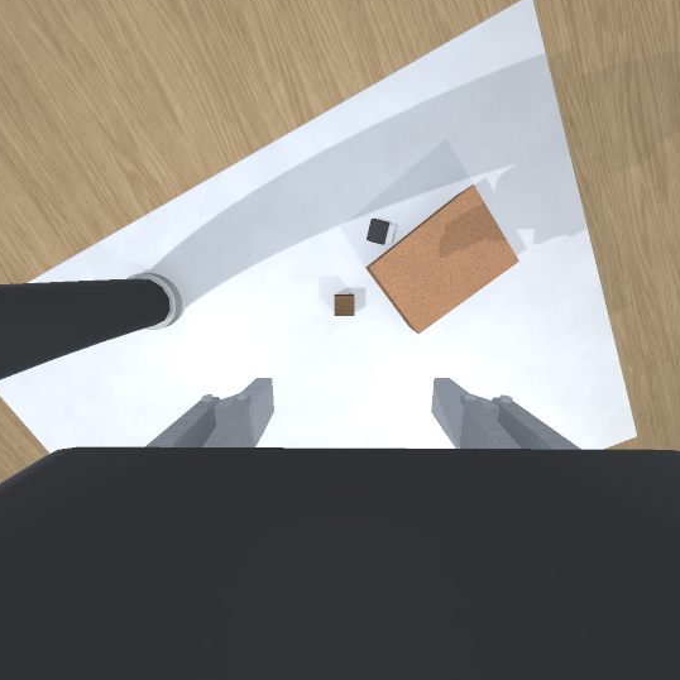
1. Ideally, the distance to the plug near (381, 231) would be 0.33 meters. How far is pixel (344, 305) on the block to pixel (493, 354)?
0.277 meters
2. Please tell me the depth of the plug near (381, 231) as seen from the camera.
0.39 meters
